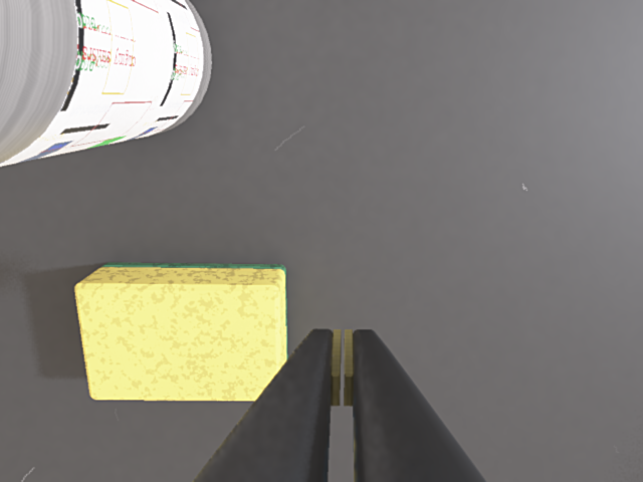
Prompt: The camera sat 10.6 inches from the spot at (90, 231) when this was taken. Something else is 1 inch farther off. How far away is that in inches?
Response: 11.6

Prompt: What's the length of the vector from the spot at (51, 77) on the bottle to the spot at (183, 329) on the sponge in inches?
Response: 6.1

